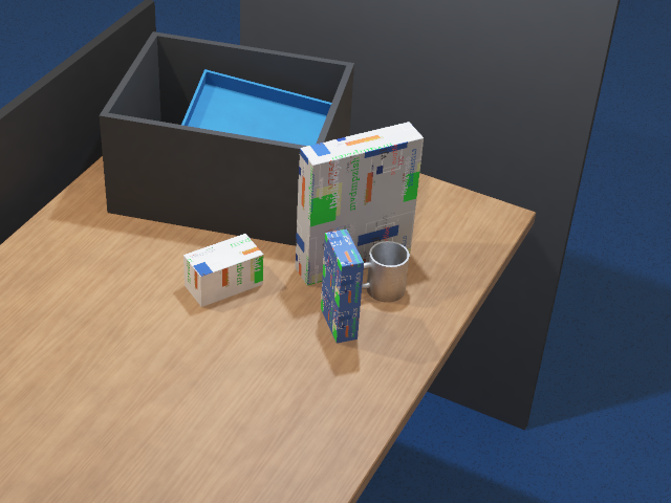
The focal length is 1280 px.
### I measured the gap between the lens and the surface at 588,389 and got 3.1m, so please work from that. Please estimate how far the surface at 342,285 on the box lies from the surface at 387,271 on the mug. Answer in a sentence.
It comes to 0.14m.

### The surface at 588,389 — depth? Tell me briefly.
3.1m from the camera.

